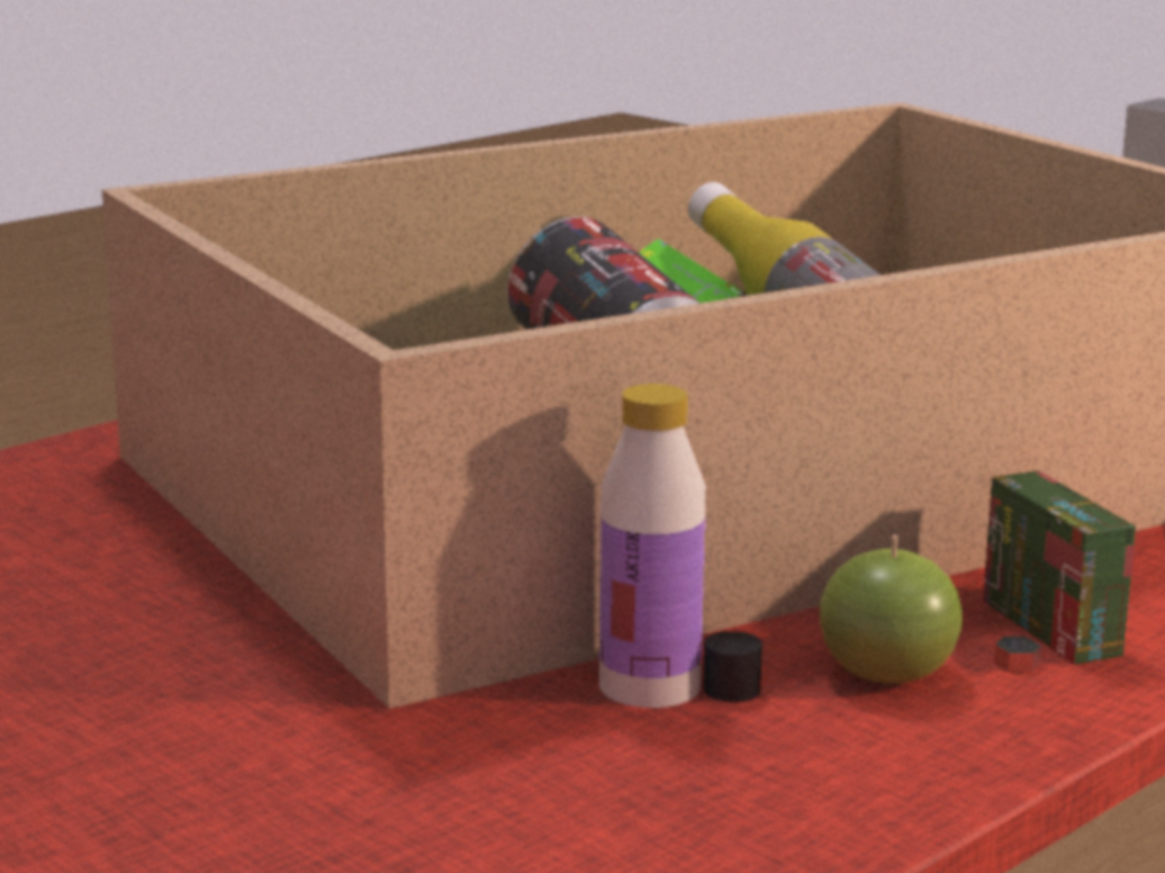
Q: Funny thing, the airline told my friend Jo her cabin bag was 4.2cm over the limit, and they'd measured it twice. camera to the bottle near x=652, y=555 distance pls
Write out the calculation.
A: Actual size ≈ 4.7 cm
Endpoints: (600, 544), (702, 546)
Size in pixels = sqrt((702 - 600)^2 + (546 - 544)^2) = 102 px
Focal length ≈ 2110 px
Depth = focal length * actual size / size in pixels = 2110 * 4.7 / 102 = 97.2 cm
